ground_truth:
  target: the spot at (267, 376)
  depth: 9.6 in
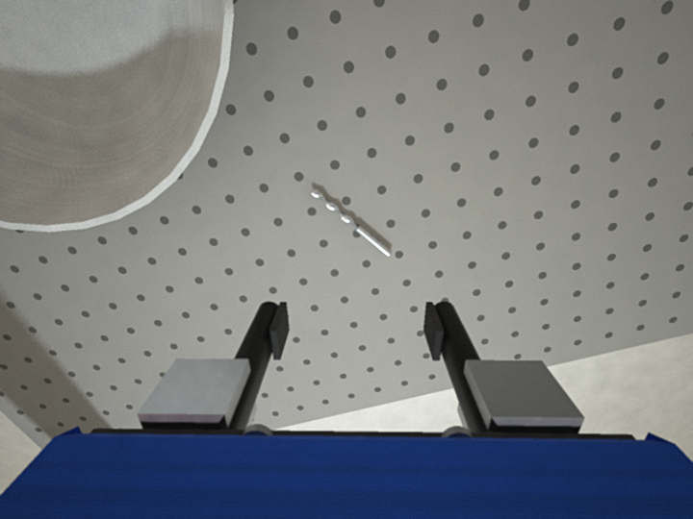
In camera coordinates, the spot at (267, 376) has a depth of 9.6 in.
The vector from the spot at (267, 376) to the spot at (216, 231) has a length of 4.6 in.
